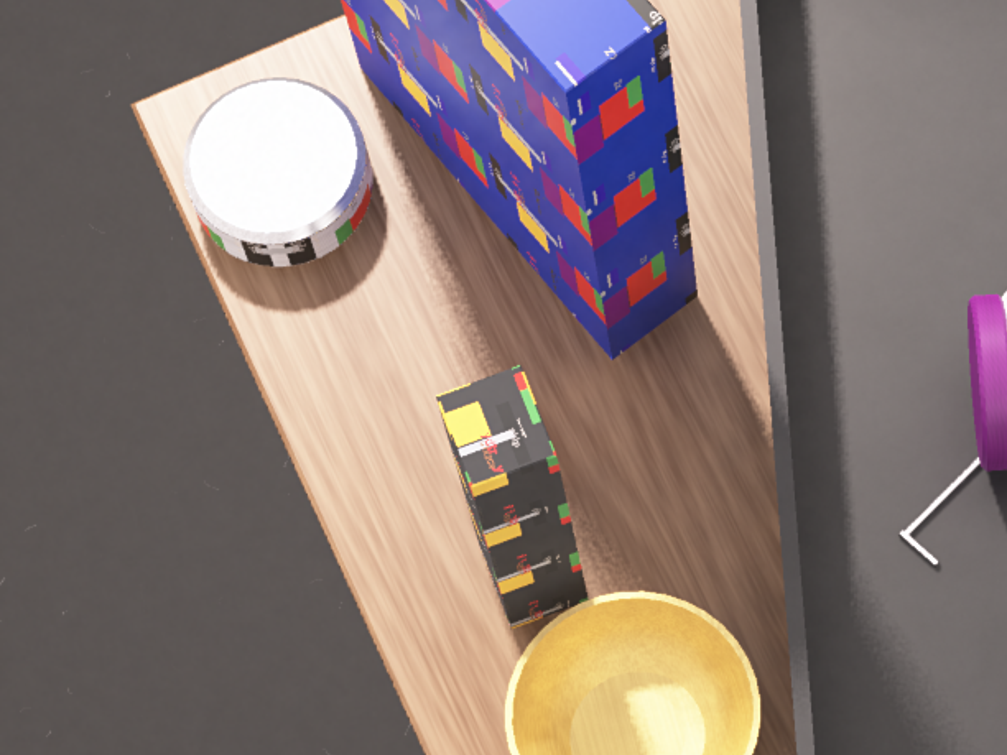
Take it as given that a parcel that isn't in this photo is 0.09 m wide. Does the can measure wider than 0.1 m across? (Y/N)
N

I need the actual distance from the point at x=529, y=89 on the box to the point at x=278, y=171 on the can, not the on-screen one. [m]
I'd say 0.25 m.

